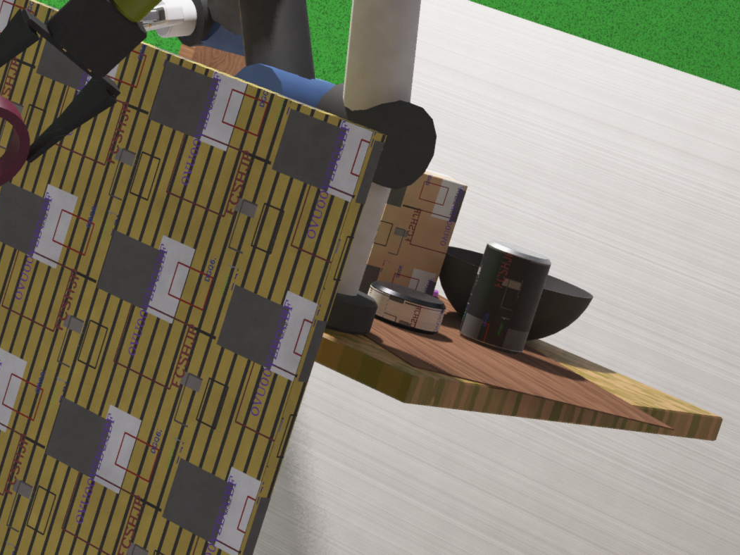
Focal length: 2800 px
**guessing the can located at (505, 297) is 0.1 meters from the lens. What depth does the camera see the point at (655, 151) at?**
Approx. 3.59 meters

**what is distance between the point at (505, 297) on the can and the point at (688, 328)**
Approx. 0.55 meters

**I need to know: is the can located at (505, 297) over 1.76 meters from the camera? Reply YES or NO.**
YES

